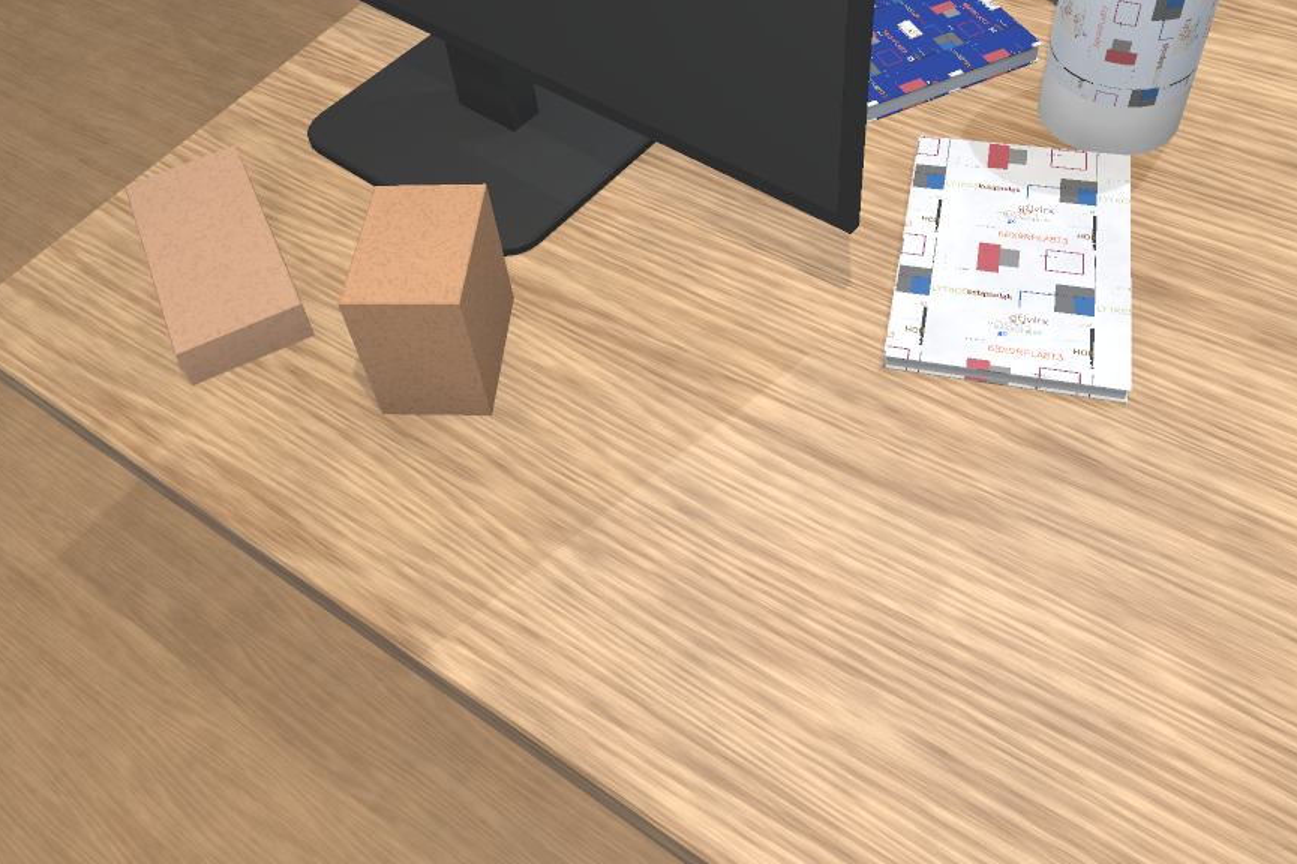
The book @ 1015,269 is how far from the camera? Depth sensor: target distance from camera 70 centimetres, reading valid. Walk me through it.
Depth = 70.0 cm (as stated)
There's nothing to calculate: the depth is 70.0 cm.
